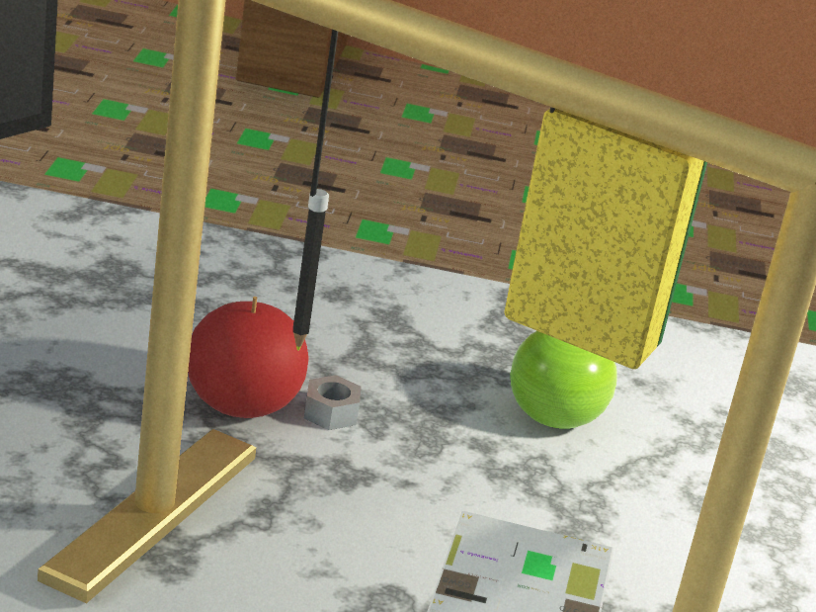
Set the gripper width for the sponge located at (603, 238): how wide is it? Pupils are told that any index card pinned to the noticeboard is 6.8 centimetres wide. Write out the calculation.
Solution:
Depth ≈ 80.1 cm
Endpoints: (523, 220), (681, 261)
Apparent size = √((681 − 523)² + (261 − 220)²) = 163 px
Focal length ≈ 1760 px
True size = depth × apparent size ÷ focal length = 80.1 × 163 ÷ 1760 = 7.4 cm
